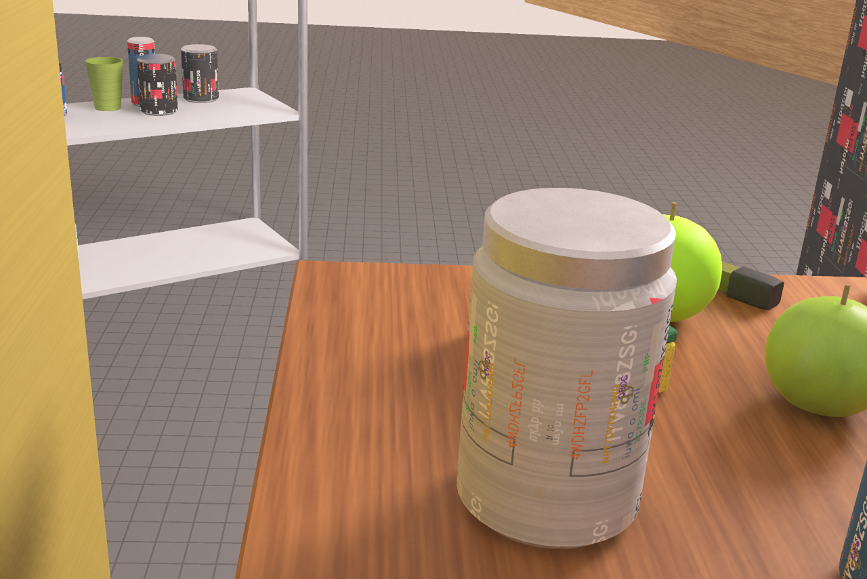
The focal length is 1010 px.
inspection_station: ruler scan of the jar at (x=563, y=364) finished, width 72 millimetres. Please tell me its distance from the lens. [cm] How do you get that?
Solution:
Physical size ≈ 7.2 cm (from the question)
Opposite edges: (466, 354), (659, 382)
Apparent size = sqrt((659 - 466)^2 + (382 - 354)^2) = 195 px
Distance = focal length * physical size / apparent size = 1010 * 7.2 / 195 = 37.3 cm
